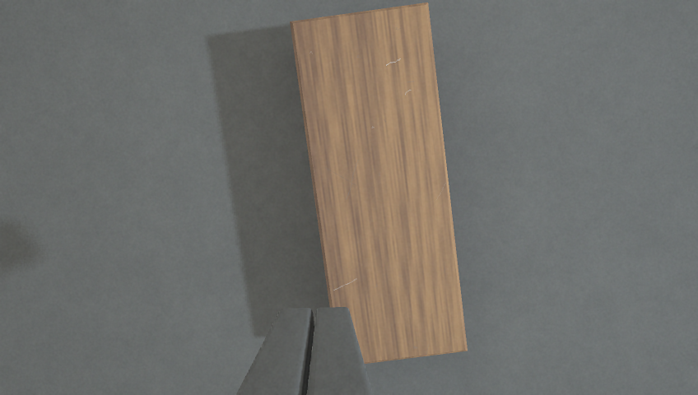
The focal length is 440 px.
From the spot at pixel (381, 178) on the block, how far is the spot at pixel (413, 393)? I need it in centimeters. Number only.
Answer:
11.3
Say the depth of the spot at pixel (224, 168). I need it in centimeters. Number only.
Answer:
20.6
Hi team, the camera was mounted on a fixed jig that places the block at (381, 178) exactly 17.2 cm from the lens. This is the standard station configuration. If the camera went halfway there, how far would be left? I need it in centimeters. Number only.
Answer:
8.6
